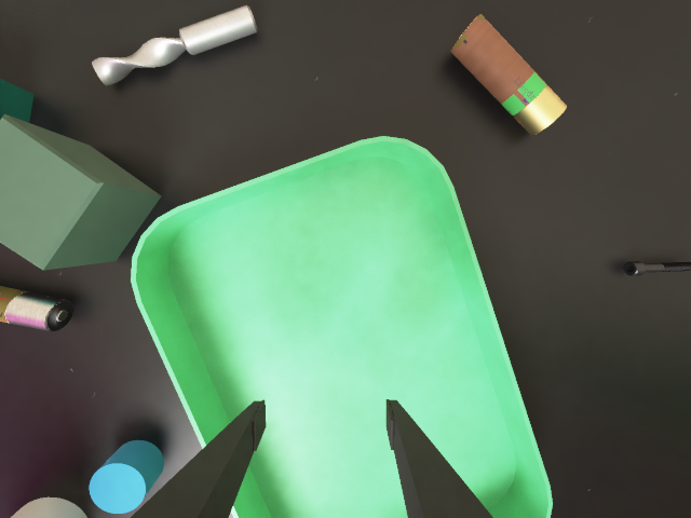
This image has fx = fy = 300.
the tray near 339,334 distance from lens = 7.3 inches
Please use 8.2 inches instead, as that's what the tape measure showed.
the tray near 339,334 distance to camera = 8.2 inches
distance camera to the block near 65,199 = 5.7 inches
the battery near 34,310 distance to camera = 7.1 inches
